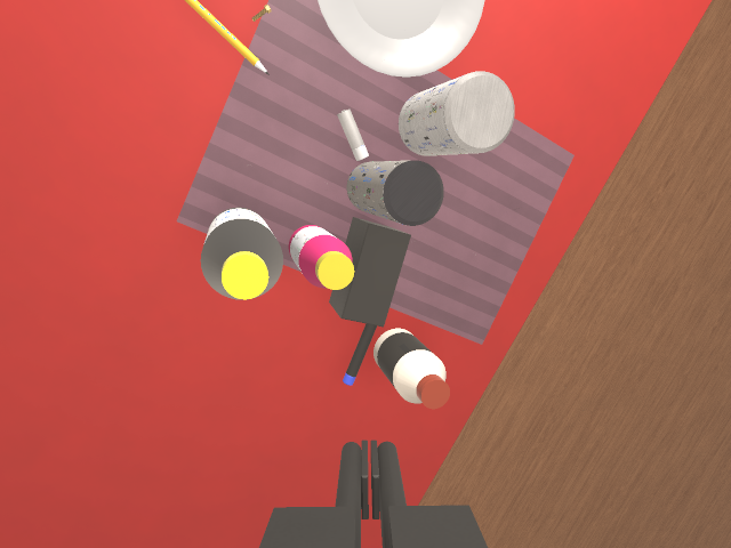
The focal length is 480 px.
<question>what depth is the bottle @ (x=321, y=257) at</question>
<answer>388 millimeters</answer>
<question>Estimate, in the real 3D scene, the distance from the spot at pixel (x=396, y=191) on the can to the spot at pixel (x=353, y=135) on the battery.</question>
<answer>130 millimeters</answer>
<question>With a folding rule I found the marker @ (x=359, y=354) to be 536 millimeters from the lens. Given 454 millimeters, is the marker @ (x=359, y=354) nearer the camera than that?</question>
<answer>no</answer>
